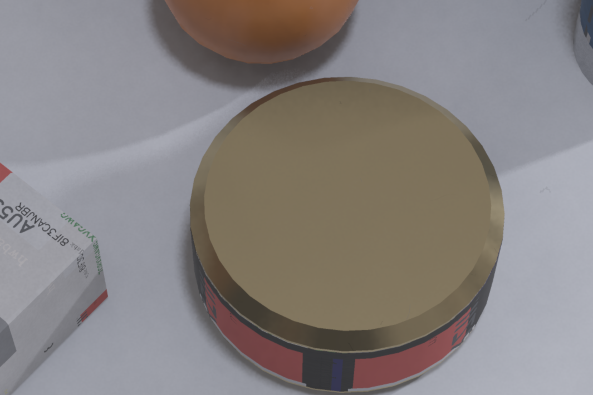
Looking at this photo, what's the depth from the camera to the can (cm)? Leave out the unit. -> 47.1
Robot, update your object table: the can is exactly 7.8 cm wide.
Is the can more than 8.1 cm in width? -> No
